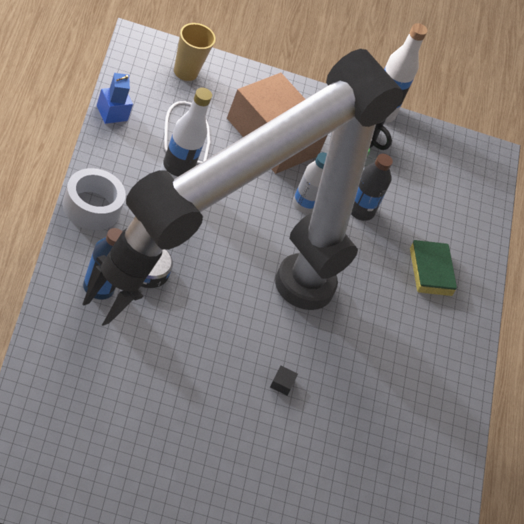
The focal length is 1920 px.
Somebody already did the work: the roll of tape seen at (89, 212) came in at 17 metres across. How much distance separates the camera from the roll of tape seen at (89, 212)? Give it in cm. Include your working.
17 metres can't be right, so I'll go by the picture.
Real size ≈ 10.5 cm
Edges: (66, 190), (121, 208)
Size in the image = √((121 - 66)² + (208 - 190)²) = 58 px
Depth = focal length · real size / size in the image = 1920 · 10.5 / 58 = 347.6 cm
